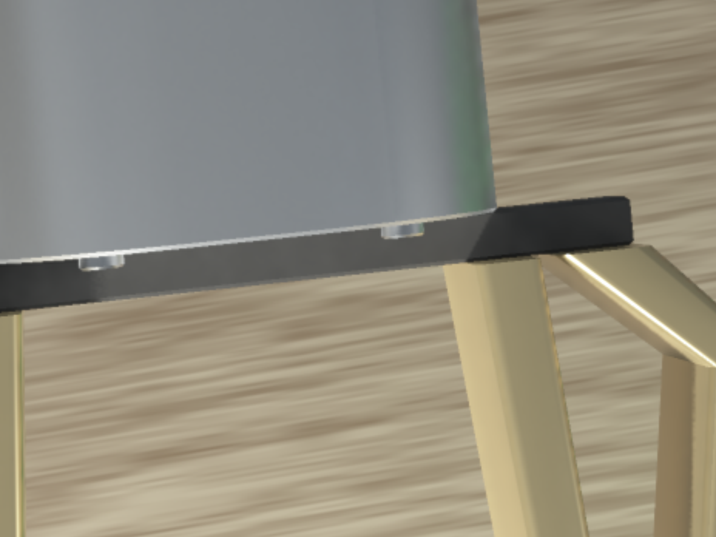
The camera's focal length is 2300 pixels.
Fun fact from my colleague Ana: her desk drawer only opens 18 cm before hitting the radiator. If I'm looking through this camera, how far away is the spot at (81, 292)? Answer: 27.1 cm
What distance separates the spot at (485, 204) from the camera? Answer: 26.7 cm
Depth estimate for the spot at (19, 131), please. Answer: 25.5 cm
